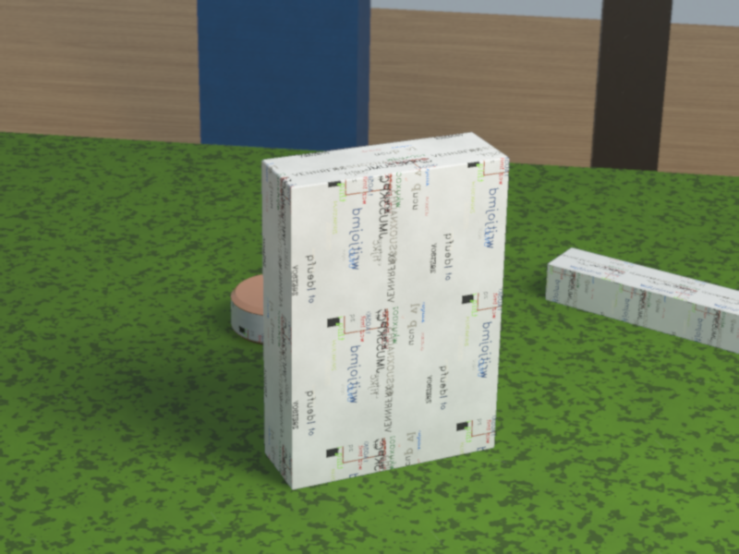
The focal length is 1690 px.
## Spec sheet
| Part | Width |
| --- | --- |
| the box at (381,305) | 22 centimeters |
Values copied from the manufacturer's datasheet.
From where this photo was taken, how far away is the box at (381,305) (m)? 1.52
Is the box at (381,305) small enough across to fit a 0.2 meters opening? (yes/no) No.
